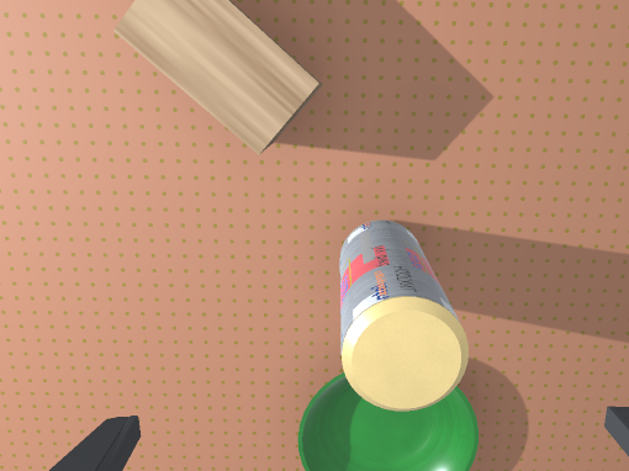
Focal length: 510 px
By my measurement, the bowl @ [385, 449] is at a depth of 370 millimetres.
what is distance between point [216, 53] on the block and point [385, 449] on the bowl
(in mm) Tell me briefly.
It comes to 290 millimetres.

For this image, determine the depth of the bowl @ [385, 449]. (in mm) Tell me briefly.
It's 370 millimetres.

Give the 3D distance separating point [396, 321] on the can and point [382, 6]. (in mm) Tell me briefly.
It comes to 190 millimetres.

